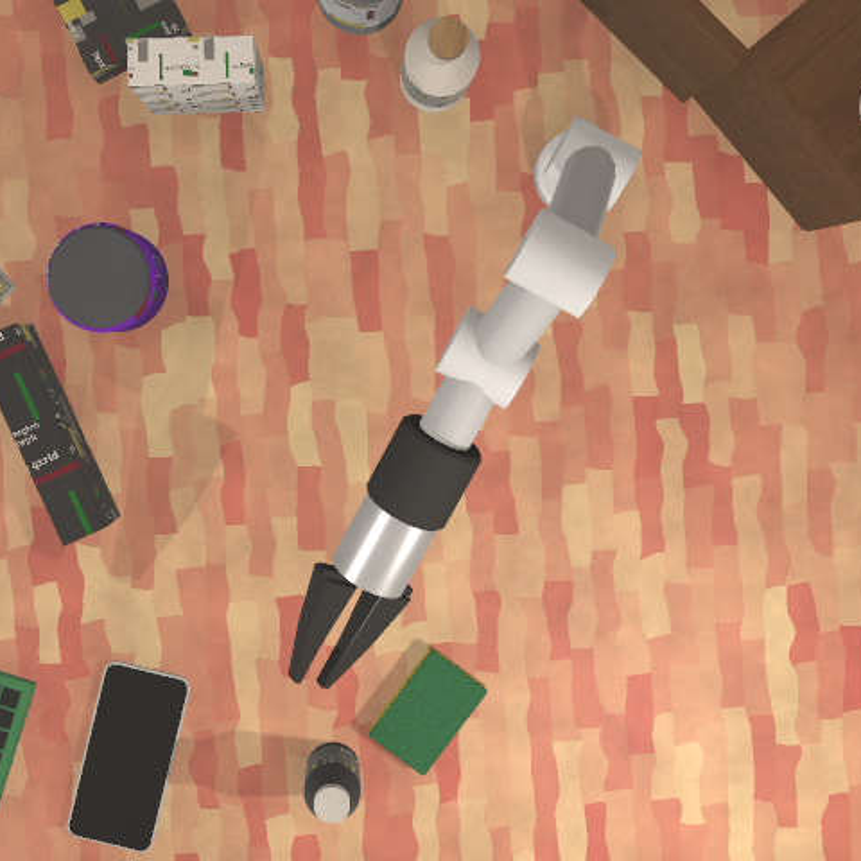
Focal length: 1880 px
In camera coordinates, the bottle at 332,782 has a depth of 1.6 m.
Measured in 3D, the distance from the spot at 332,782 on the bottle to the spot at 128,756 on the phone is 0.2 m.
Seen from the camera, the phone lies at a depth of 1.7 m.
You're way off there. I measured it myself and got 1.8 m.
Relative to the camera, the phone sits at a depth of 1.8 m.
